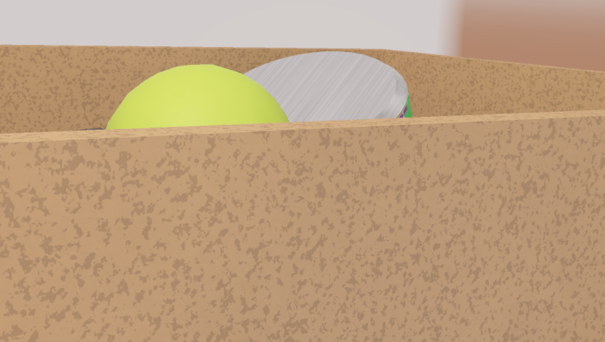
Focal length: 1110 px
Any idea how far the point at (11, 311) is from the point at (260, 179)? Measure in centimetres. 5.2 cm
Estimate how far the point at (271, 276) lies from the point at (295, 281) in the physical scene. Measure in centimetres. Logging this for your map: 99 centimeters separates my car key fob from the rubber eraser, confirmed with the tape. 0.6 cm
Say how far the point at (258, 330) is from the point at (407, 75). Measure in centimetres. 33.9 cm
